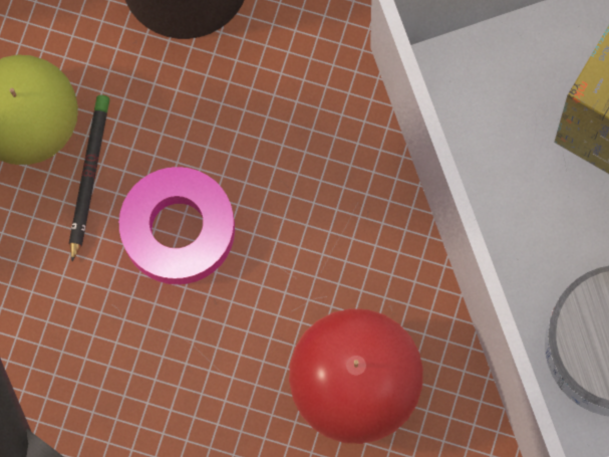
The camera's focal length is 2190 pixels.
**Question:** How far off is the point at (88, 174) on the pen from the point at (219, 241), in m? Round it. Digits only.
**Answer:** 0.1

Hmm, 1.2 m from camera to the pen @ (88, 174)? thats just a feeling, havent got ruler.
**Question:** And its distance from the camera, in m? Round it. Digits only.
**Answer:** 1.3

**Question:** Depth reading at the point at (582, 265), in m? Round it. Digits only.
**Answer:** 1.3

